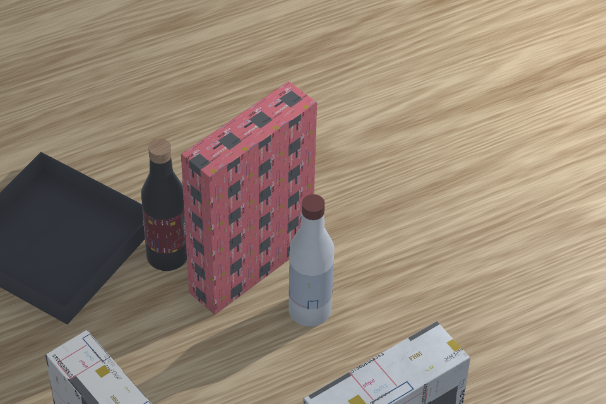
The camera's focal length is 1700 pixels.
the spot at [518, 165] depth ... 2.56 m
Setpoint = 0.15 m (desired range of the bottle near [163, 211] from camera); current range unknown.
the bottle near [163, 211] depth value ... 2.32 m
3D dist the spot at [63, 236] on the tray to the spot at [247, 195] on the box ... 0.35 m
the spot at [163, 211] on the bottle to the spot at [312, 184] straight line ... 0.21 m
